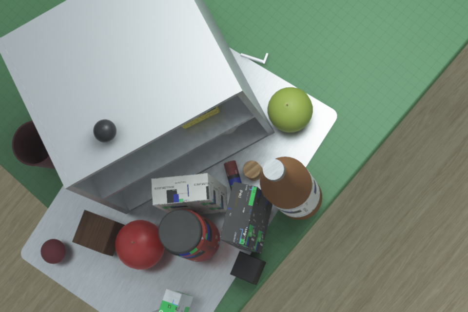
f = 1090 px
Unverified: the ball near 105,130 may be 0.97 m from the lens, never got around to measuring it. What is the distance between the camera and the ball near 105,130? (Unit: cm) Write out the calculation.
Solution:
Actual size ≈ 3.2 cm
Edges: (93, 131), (116, 131)
Size in pixels = 116 − 93 = 23 px
Distance from the camera = focal length × actual size ÷ size in pixels = 1090 × 3.2 ÷ 23 = 151.7 cm
